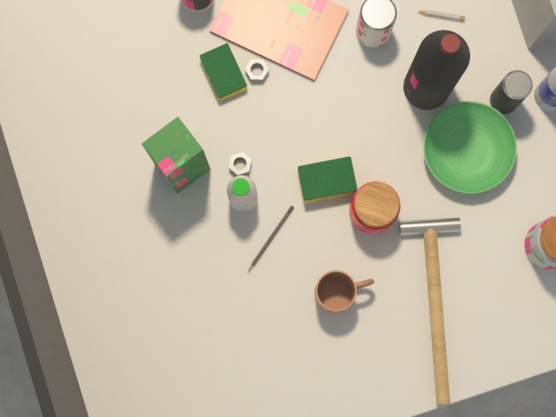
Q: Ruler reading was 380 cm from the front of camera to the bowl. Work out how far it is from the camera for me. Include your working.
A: Distance from the camera ≈ 380.0 cm (from the question)
No estimate is needed, so the answer is 380.0 cm.
